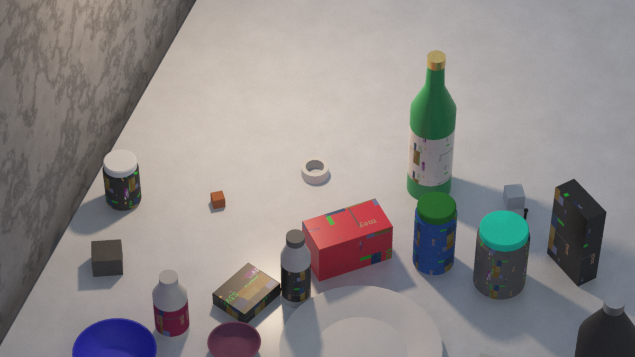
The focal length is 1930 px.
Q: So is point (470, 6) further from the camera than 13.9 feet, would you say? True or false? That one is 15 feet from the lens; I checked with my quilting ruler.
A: True
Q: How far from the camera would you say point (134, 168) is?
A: 13.3 feet
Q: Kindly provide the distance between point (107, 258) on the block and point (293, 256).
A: 1.3 feet
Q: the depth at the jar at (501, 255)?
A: 12.6 feet
